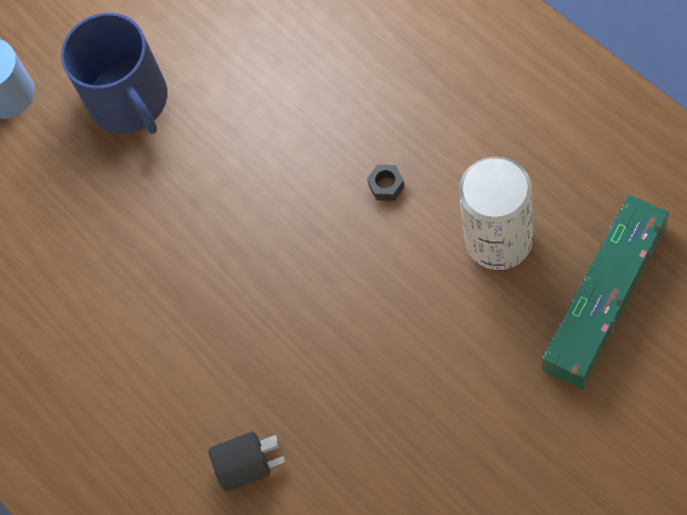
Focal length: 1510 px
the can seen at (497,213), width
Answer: 0.06 m.
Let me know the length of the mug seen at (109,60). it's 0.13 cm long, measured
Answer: 0.13 cm can't be right. It looks like about 0.13 m.
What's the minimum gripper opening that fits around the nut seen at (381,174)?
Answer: 0.03 m.
